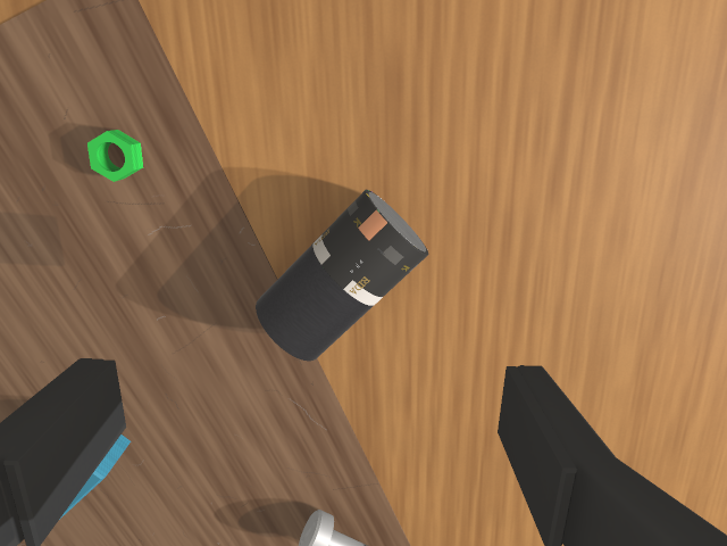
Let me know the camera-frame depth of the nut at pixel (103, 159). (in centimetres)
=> About 18.4 cm
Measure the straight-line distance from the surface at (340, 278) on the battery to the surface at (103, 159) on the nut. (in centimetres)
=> About 10.3 cm
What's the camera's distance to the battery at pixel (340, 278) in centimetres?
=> About 16.7 cm
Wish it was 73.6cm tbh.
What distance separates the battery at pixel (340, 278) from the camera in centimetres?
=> About 16.7 cm
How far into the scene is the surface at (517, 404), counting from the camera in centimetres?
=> About 9.9 cm
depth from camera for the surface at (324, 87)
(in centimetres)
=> About 17.8 cm
